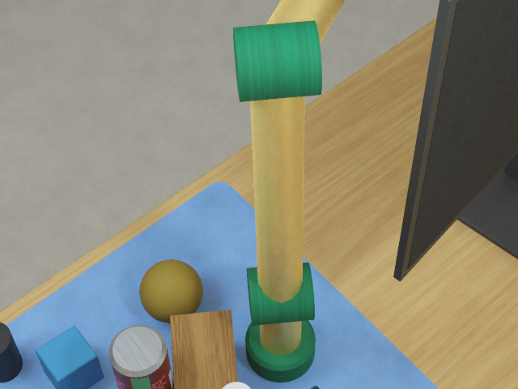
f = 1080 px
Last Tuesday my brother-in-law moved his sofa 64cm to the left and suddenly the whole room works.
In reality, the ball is 6.5cm wide.
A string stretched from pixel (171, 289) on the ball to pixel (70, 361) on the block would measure 12.3cm.
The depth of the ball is 109.9cm.
